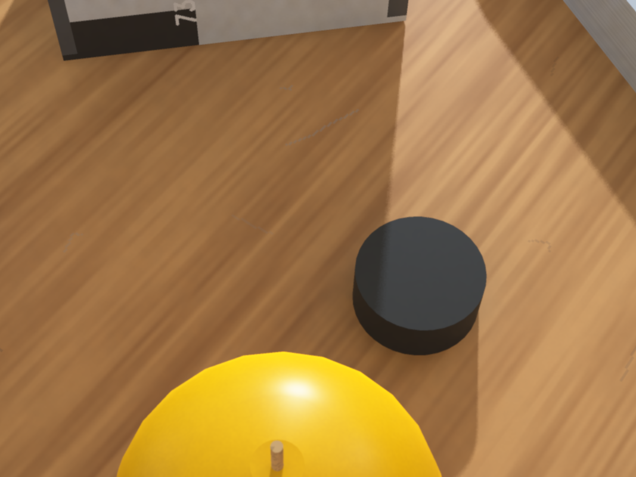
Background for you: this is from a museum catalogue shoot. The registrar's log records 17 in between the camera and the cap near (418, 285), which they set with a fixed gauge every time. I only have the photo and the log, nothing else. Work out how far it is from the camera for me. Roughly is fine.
17 in.

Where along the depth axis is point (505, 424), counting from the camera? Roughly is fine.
About 17 in.

